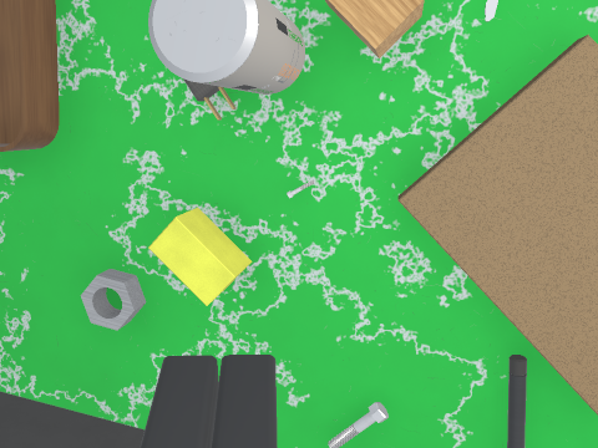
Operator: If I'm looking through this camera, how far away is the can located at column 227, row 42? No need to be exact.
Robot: 0.25 meters
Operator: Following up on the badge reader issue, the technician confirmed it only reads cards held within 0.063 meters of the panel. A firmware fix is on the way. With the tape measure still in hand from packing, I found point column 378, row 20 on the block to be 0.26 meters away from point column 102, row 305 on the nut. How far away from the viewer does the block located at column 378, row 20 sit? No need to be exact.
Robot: 0.29 meters
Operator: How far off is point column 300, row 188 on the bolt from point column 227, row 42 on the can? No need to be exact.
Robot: 0.14 meters
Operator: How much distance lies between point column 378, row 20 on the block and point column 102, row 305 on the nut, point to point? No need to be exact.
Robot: 0.26 meters
